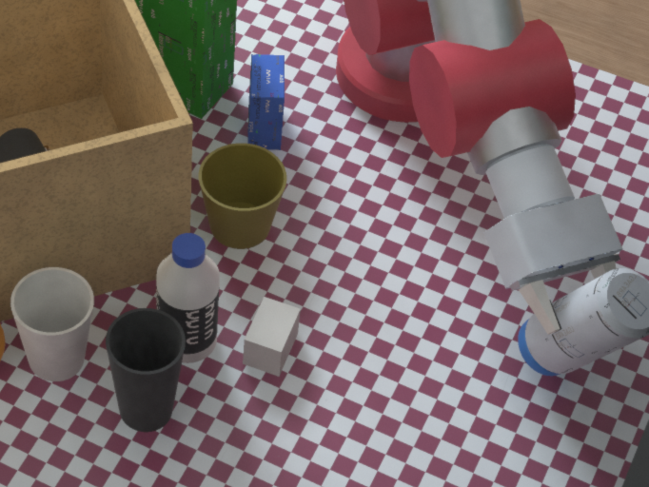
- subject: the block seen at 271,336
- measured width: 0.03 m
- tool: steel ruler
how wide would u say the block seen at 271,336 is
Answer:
0.03 m.
